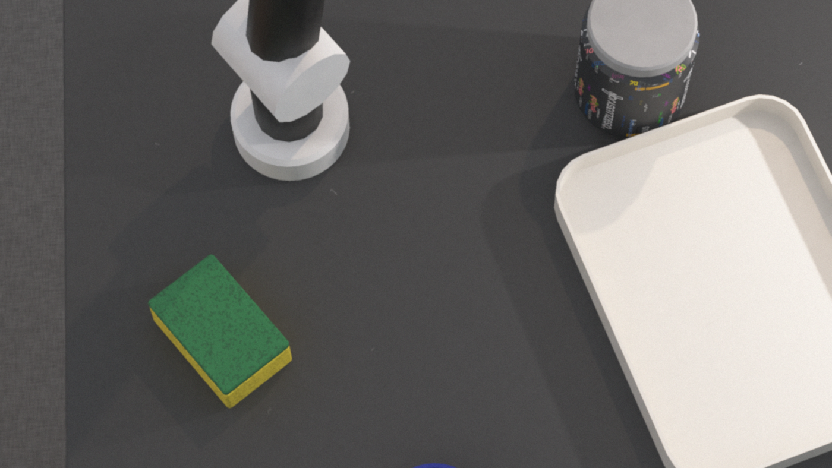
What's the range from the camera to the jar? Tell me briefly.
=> Its depth is about 1.6 meters.
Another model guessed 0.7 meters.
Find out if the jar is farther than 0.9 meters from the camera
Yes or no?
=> yes
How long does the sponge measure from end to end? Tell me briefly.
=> That's around 0.1 meters.
